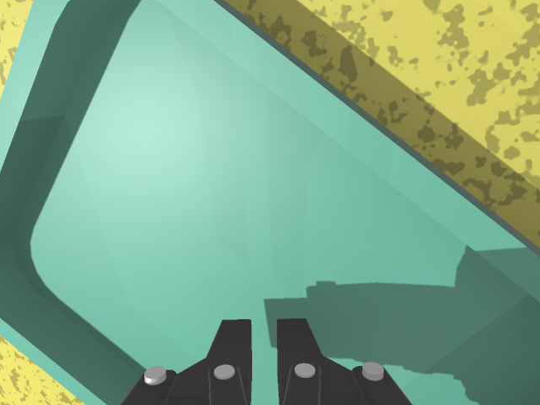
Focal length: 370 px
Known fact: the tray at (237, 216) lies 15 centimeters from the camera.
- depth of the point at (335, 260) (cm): 14.5
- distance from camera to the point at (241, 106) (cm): 13.6
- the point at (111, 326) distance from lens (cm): 18.7
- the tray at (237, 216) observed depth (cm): 15
